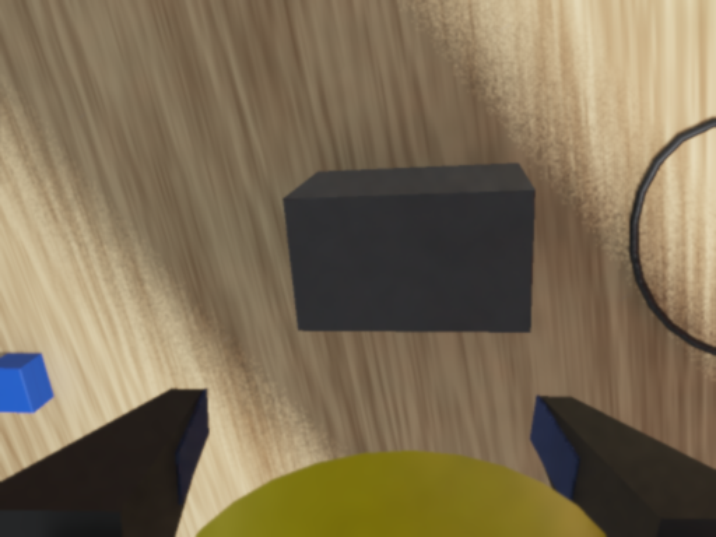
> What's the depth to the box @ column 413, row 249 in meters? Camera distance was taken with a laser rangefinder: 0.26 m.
0.26 m
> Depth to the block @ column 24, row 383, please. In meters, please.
around 0.389 m
